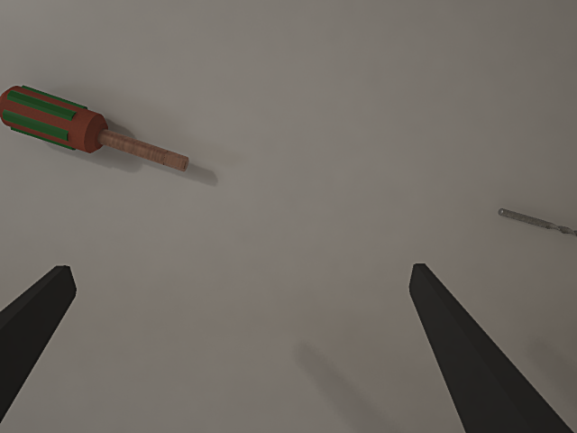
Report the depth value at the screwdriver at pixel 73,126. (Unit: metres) 0.166
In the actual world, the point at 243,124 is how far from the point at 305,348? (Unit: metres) 0.126
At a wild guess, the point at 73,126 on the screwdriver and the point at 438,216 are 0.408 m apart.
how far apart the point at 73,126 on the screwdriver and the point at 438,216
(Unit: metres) 0.178
